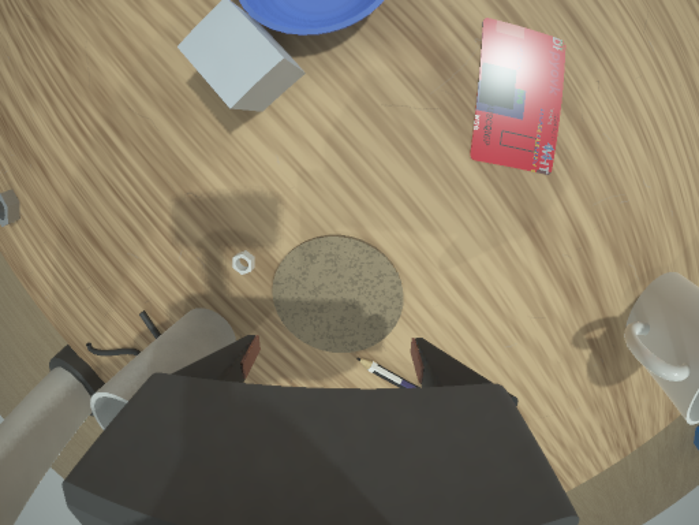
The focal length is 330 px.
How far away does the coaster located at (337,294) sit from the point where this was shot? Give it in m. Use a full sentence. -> The distance between the lens and the coaster located at (337,294) is 0.211 metres.
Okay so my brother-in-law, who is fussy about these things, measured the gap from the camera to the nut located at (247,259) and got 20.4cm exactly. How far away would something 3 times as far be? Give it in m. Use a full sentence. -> Going by the figure you gave, it's 0.612 metres.
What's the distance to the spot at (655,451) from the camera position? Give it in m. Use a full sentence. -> The depth of the spot at (655,451) is 1.205 metres.
